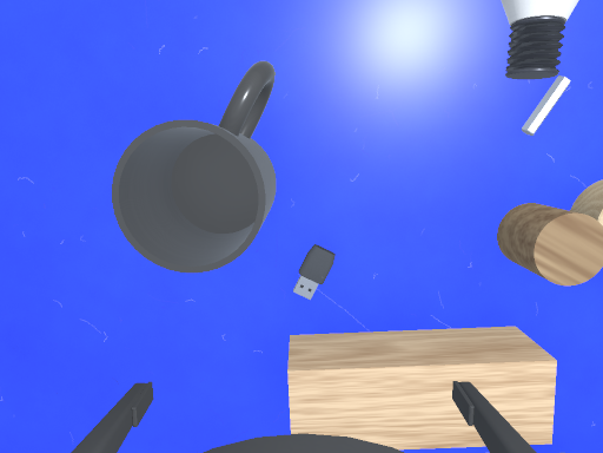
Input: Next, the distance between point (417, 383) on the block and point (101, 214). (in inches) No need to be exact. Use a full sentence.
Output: In the real scene, point (417, 383) on the block and point (101, 214) are separated by 8 inches, point to point.
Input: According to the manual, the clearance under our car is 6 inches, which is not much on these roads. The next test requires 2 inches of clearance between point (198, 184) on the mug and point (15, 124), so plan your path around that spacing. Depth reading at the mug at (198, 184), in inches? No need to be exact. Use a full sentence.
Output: Along the camera's viewing axis, the mug at (198, 184) is 10 inches out.
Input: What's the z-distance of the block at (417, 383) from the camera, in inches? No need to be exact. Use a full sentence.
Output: The camera is separated from the block at (417, 383) by 9 inches.
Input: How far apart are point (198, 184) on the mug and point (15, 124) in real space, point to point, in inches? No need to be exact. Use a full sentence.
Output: Between point (198, 184) on the mug and point (15, 124), the distance is 4 inches.
